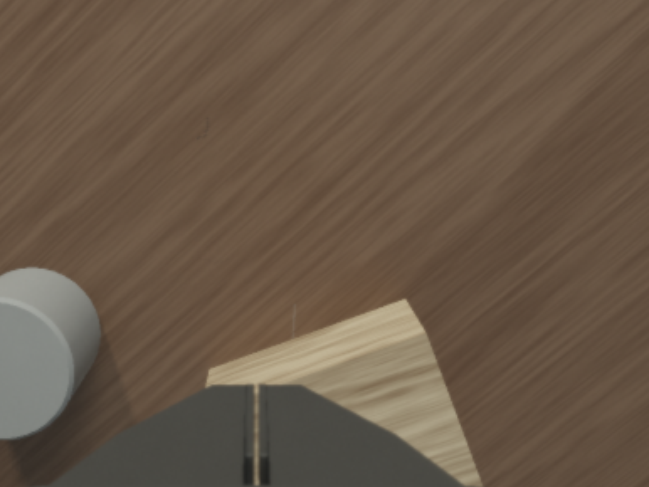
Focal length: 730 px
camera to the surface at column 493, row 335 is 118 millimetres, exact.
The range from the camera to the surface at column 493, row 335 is 118 millimetres.
